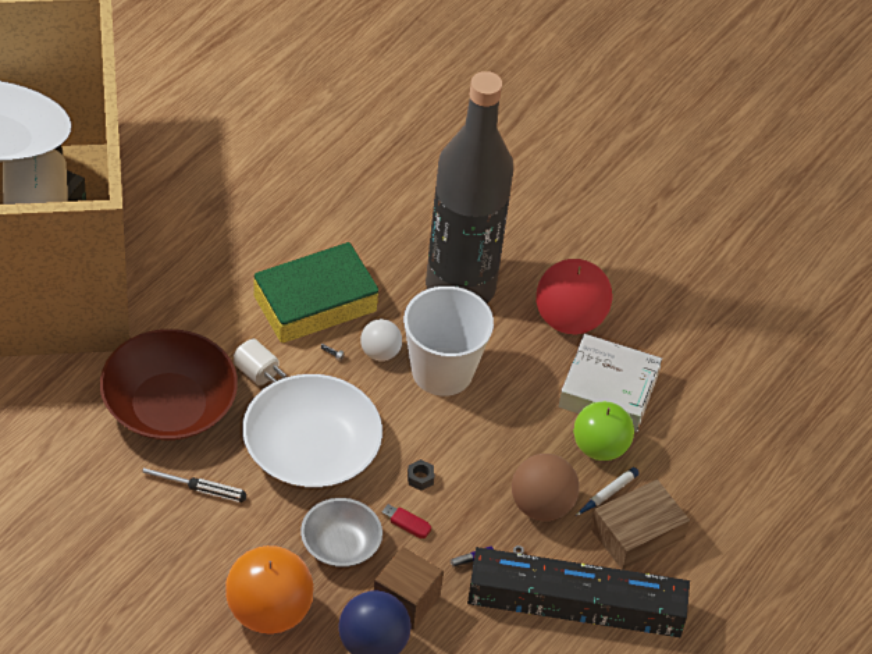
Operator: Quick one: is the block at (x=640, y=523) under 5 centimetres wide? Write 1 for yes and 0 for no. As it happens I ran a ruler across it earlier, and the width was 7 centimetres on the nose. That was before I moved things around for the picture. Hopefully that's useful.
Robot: 0
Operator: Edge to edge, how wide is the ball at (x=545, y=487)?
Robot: 5 centimetres
